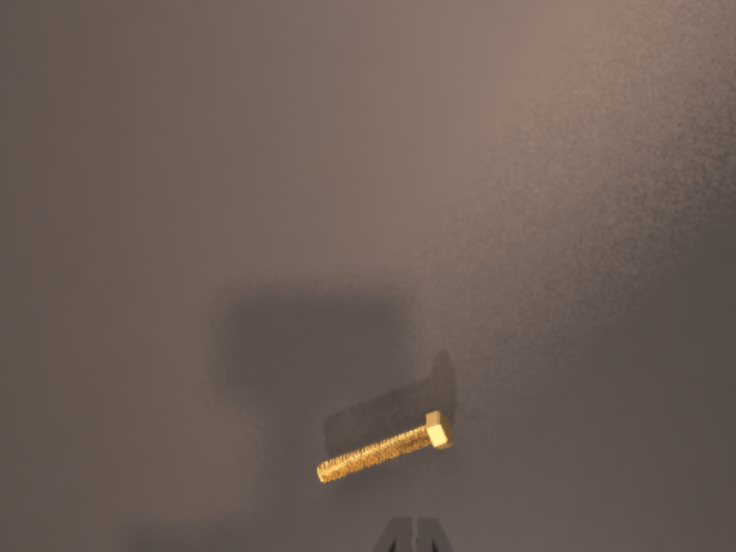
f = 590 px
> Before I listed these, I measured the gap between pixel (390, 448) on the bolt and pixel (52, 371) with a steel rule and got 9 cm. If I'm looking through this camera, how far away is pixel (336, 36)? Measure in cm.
It's 12.5 centimeters away.
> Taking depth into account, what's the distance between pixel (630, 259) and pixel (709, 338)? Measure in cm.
2.1 centimeters
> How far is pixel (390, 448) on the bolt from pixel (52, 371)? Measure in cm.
It comes to 9 centimeters.
